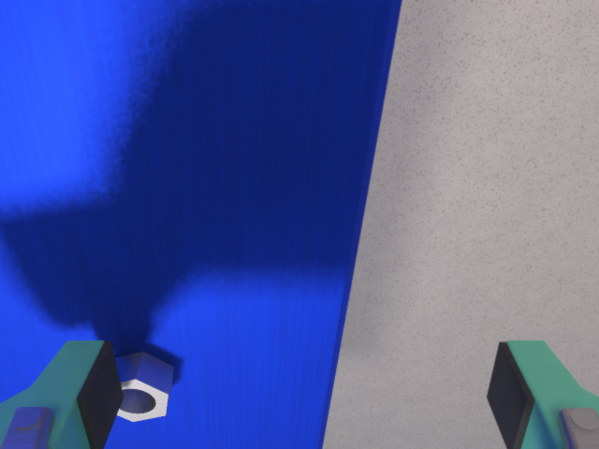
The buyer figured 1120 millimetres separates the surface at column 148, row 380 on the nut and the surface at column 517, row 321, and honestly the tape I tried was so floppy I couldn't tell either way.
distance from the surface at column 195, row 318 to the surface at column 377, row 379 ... 1557 millimetres.
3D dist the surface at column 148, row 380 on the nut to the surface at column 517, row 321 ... 1476 millimetres.
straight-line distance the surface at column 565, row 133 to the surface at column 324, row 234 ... 1136 millimetres.
